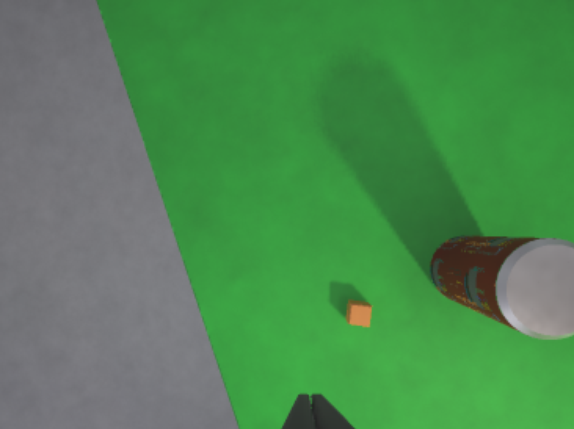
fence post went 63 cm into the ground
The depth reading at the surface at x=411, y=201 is 33.8 cm.
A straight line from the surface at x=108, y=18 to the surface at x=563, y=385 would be 59.9 cm long.
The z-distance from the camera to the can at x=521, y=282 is 21.2 cm.
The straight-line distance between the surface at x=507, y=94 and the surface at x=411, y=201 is 13.8 cm.
